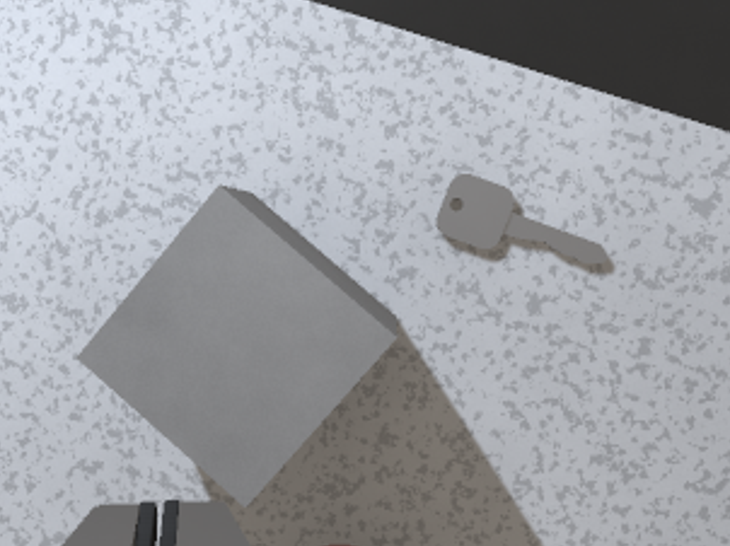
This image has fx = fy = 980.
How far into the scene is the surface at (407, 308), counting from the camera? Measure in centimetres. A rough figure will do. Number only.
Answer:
31
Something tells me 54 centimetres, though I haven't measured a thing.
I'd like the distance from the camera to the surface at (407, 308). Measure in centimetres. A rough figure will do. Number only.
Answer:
31
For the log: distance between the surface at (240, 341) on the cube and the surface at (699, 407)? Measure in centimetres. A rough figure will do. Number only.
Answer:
15
